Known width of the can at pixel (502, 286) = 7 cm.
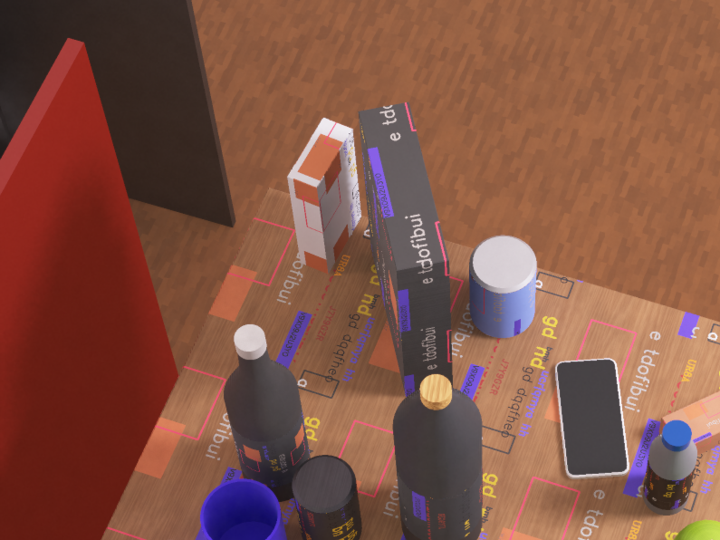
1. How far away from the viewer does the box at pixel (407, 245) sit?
It's 196 cm away.
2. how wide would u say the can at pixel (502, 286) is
7 cm
